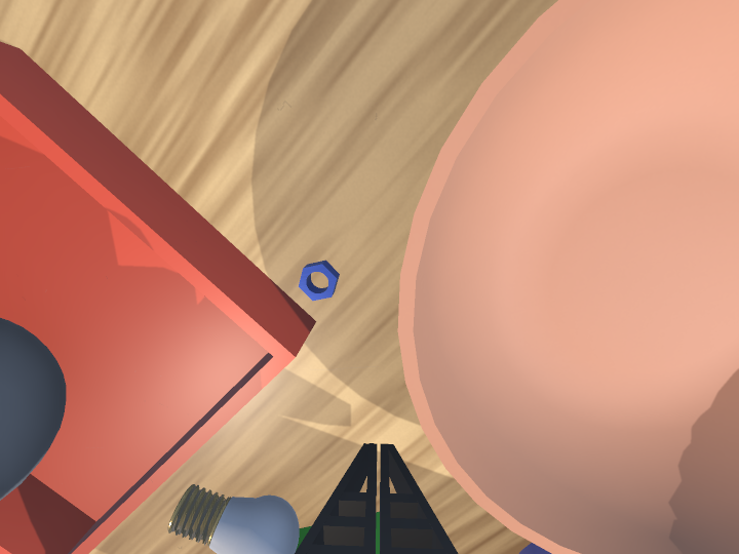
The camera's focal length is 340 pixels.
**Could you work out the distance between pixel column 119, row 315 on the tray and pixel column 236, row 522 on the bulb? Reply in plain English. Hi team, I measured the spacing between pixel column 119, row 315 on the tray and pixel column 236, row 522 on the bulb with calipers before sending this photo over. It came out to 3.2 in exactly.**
3.2 in

